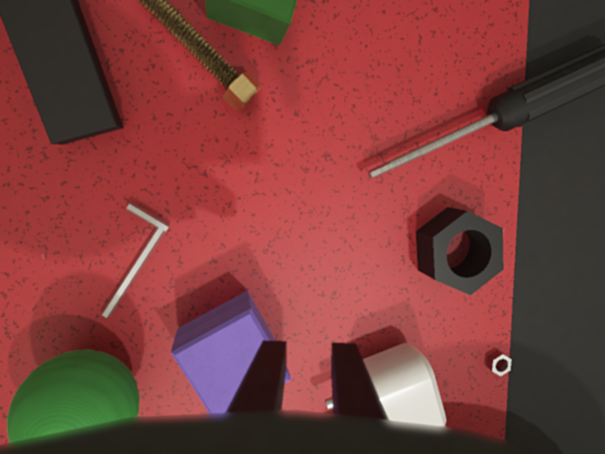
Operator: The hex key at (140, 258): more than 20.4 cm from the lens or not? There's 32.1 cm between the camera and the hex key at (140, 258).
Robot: yes
